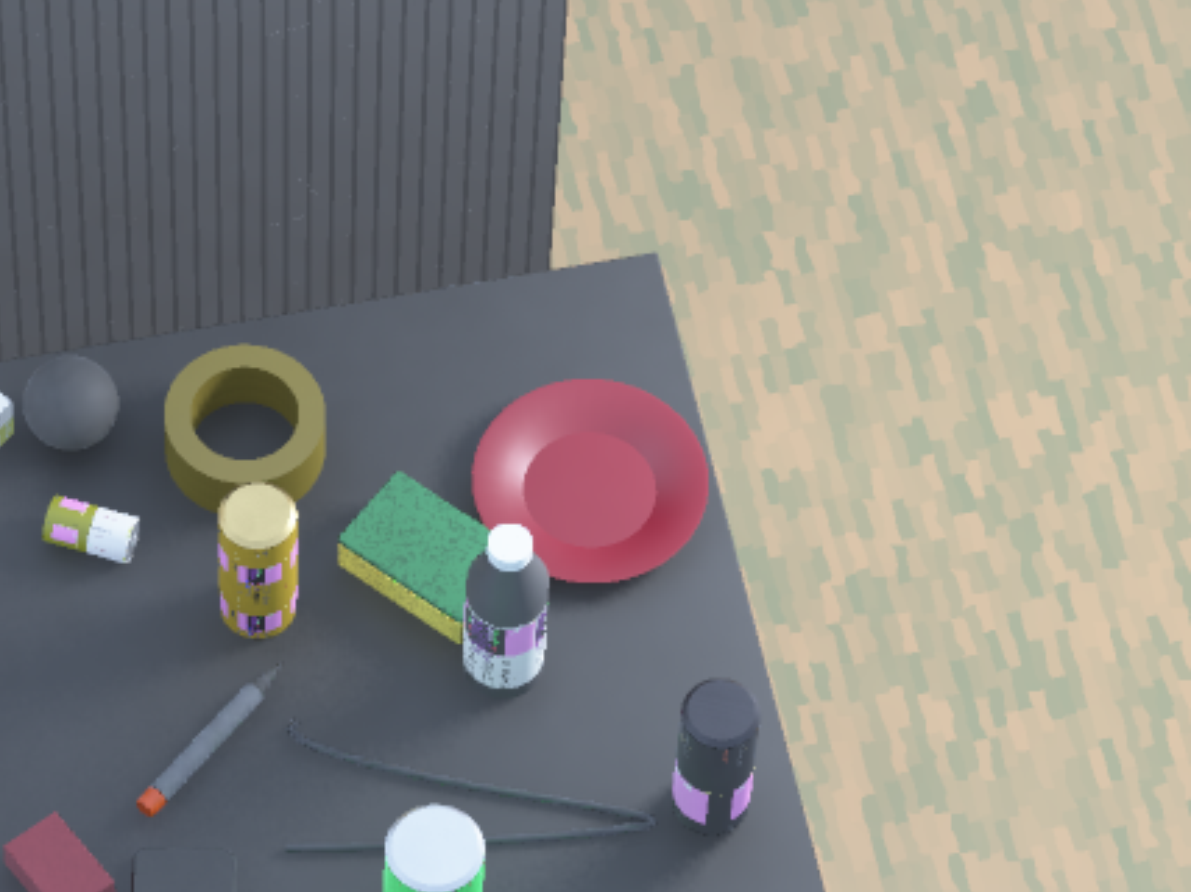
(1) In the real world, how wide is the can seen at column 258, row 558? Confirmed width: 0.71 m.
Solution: That 0.71 m doesn't fit this picture. I'd estimate 0.05 m.
